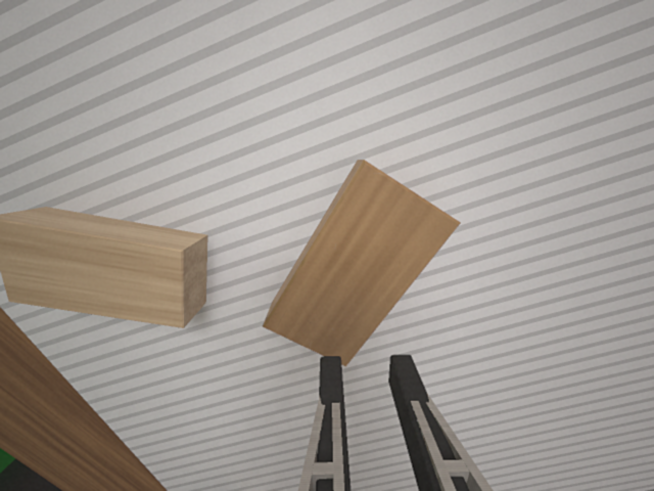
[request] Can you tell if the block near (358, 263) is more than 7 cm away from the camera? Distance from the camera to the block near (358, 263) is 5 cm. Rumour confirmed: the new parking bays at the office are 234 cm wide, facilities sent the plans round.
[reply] No
